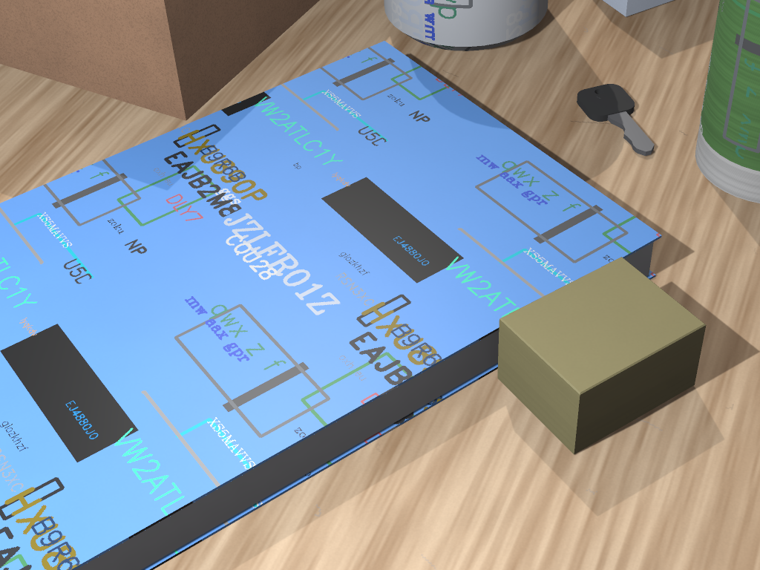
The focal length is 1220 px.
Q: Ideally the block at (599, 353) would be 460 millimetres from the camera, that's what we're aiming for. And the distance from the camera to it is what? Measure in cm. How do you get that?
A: Physical size ≈ 6.0 cm
Opposite edges: (517, 397), (679, 304)
Apparent size = √((679 − 517)² + (397 − 304)²) = 187 px
Depth = focal length × physical size / apparent size = 1220 × 6.0 / 187 = 39.1 cm
